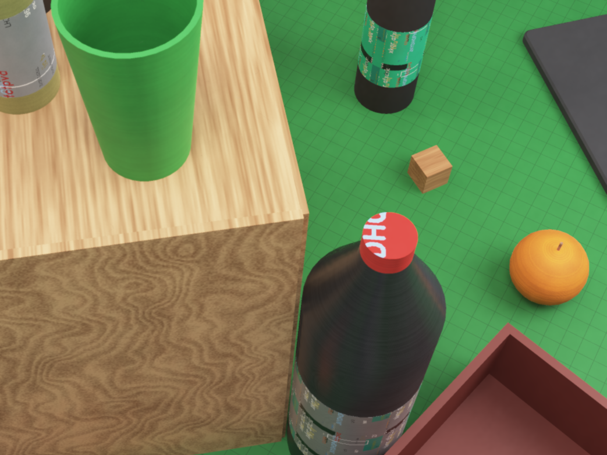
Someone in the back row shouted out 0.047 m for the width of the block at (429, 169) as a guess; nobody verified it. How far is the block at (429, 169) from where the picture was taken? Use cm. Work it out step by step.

Actual size ≈ 3.8 cm
Opposite edges: (411, 177), (448, 161)
Size in the image = √((448 - 411)² + (177 - 161)²) = 40 px
Focal length ≈ 1000 px
Distance = focal length · actual size / size in the image = 1000 · 3.8 / 40 = 95.0 cm
